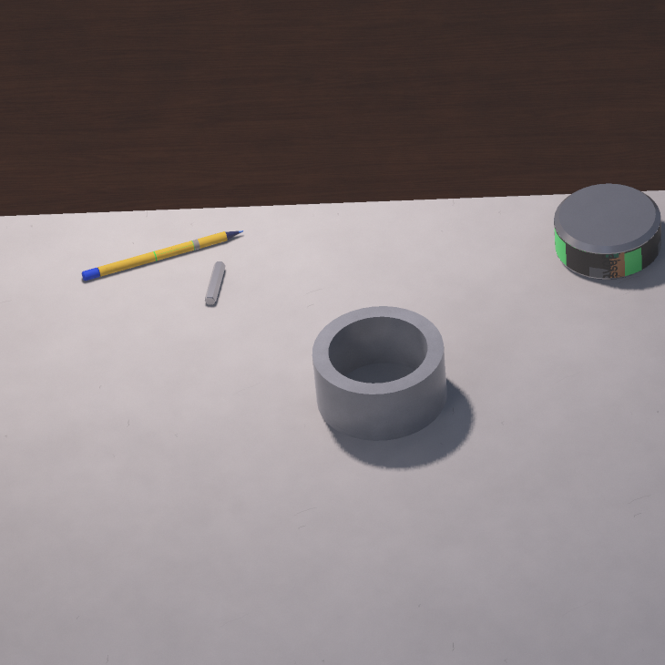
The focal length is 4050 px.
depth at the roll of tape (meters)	3.05
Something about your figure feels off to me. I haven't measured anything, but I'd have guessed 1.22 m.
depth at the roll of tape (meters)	3.05
